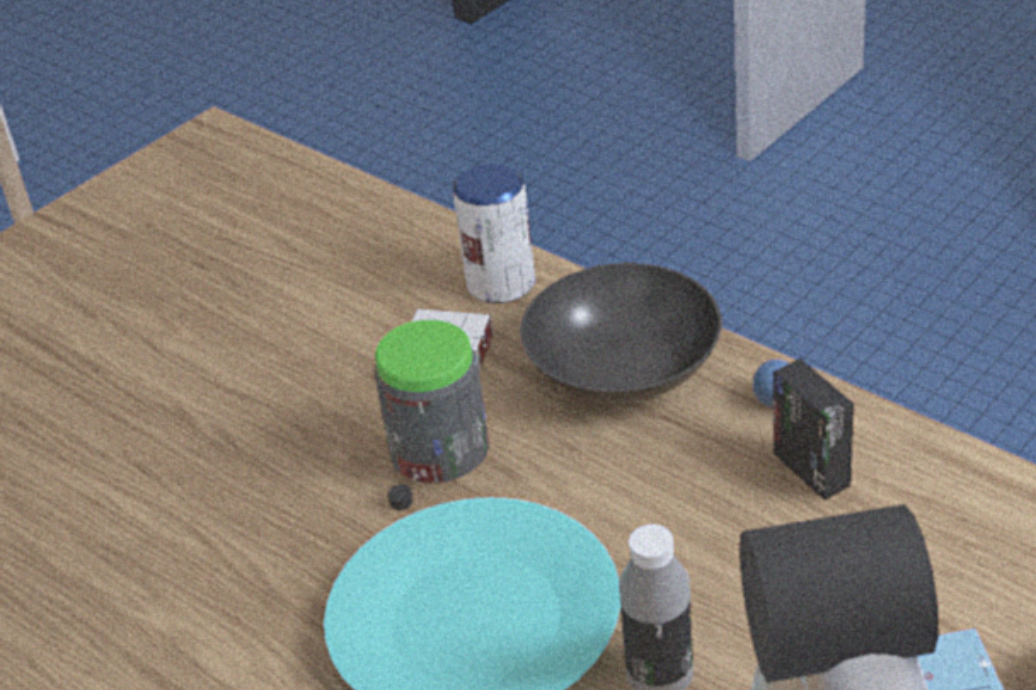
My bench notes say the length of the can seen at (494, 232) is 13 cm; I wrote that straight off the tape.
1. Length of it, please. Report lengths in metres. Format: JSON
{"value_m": 0.13}
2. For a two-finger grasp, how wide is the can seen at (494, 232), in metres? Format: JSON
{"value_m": 0.06}
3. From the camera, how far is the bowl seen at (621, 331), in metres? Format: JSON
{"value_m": 1.55}
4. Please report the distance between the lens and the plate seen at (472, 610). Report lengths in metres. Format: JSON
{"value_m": 1.3}
